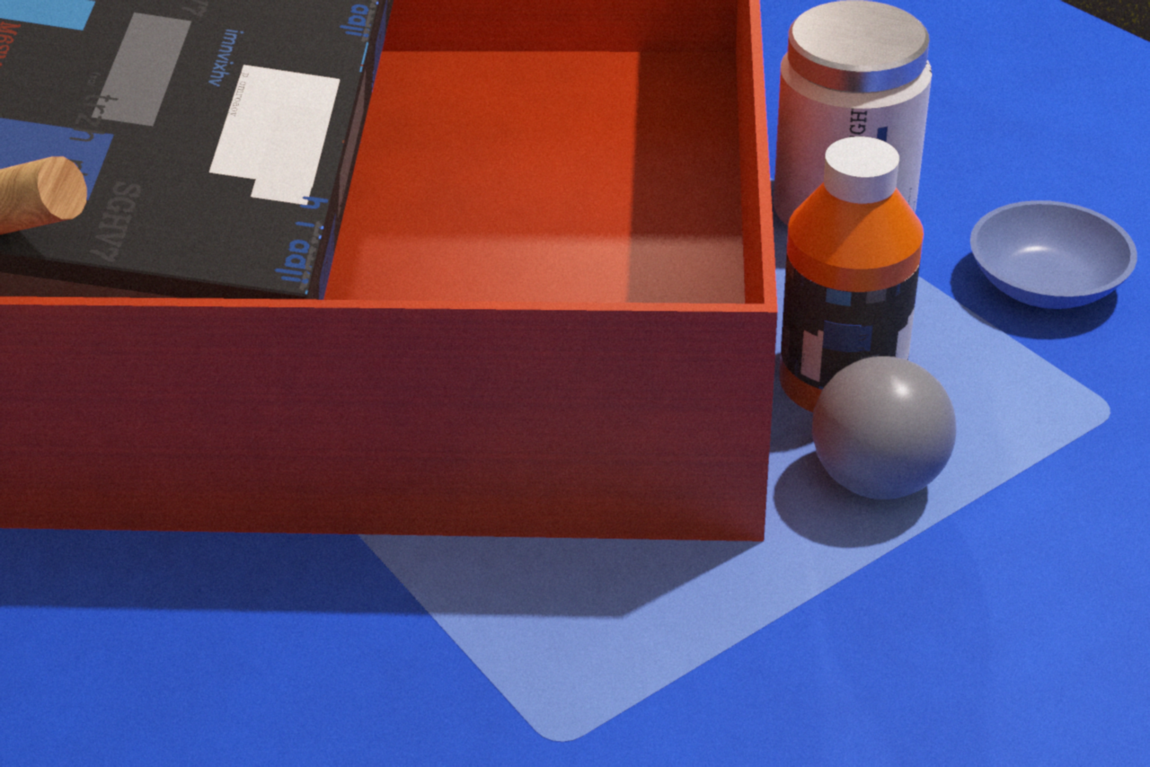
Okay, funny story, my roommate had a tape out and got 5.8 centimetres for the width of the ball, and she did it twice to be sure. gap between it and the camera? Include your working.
Real size ≈ 5.8 cm, as given
Edges: (833, 377), (934, 478)
Apparent size = sqrt((934 - 833)^2 + (478 - 377)^2) = 143 px
Focal length ≈ 1760 px
Distance = focal length * real size / apparent size = 1760 * 5.8 / 143 = 71.4 cm
